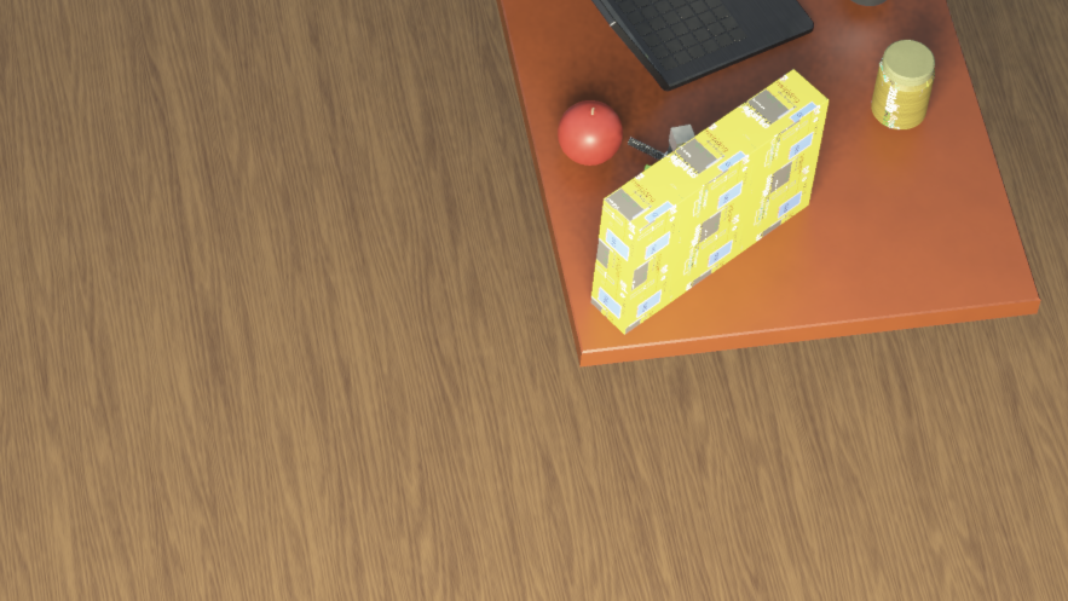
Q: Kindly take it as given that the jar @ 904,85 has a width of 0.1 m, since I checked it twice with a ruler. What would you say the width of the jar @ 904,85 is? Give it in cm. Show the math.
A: True size ~ 10.0 cm (given)
There's nothing to calculate: the width is 10.0 cm.
